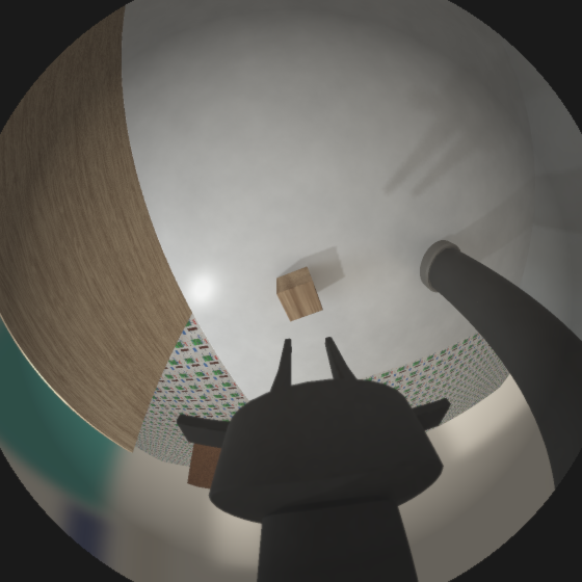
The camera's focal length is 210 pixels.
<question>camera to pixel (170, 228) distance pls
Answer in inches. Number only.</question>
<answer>9.2</answer>
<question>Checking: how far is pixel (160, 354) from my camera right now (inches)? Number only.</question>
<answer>23</answer>
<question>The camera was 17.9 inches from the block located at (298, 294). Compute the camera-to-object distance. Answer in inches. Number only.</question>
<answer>17.9</answer>
